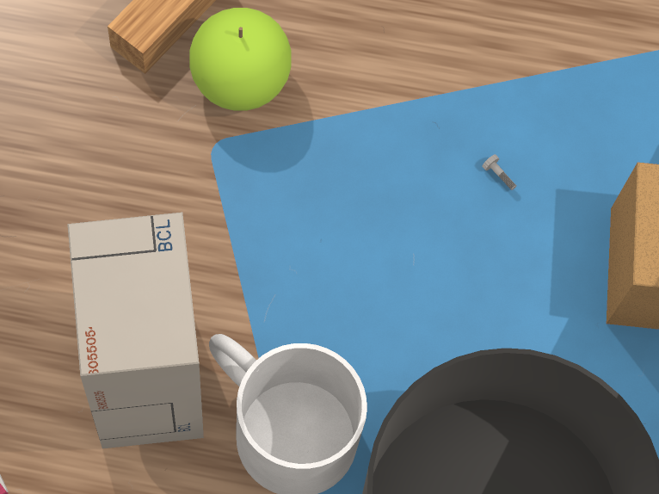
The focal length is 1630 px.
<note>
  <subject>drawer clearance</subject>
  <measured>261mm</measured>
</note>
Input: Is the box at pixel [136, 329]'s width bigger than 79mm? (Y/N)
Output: N
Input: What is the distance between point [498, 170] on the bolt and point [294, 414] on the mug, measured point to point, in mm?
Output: 217mm
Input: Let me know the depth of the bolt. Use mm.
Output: 1089mm
